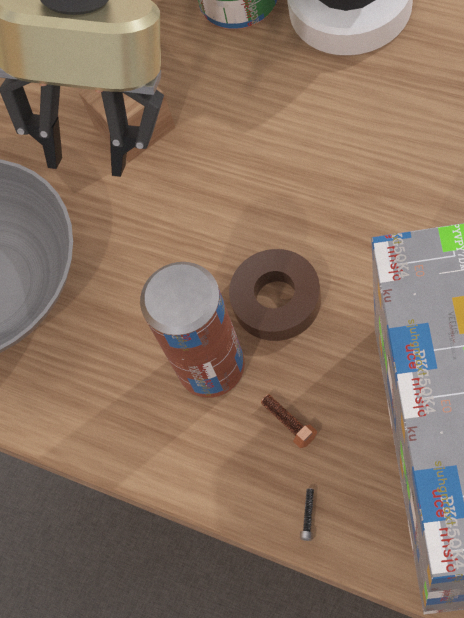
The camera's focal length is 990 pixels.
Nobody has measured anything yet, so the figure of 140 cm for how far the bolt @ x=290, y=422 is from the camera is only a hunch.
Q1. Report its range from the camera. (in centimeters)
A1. 73

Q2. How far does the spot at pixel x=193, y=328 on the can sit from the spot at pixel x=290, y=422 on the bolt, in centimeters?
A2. 13

